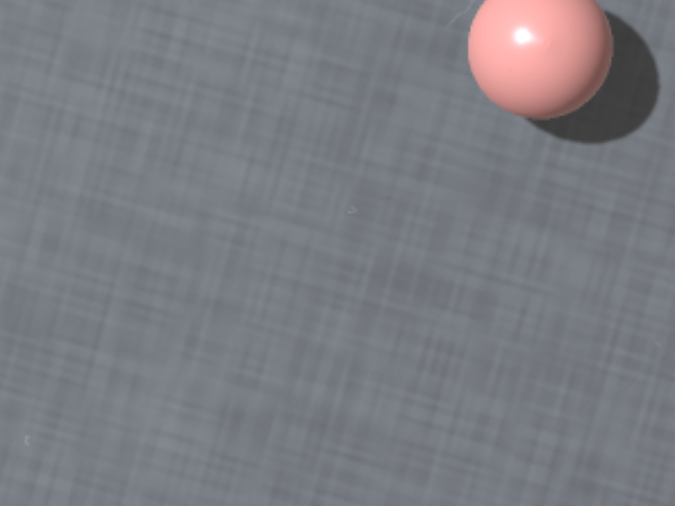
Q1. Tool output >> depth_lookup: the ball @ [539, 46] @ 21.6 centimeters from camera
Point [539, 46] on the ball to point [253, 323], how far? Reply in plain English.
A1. Going straight from point [539, 46] on the ball to point [253, 323] covers 9.6 centimeters.

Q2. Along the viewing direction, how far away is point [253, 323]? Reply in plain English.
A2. Point [253, 323] has a depth from the camera of 26.2 centimeters.

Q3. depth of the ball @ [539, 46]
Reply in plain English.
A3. The scene depth at the ball @ [539, 46] is 21.6 centimeters.

